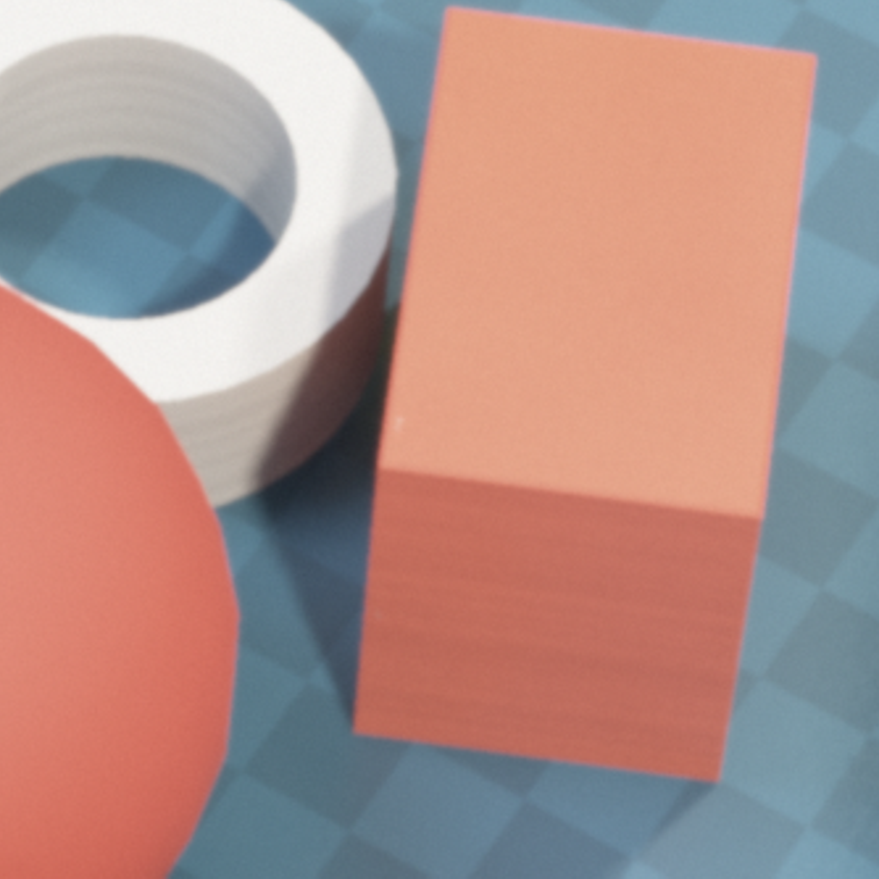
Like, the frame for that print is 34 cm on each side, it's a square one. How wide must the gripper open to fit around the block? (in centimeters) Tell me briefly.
Maybe 3.2 cm.
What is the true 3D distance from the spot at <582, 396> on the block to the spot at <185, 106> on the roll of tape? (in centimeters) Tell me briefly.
I get 7.2 cm.
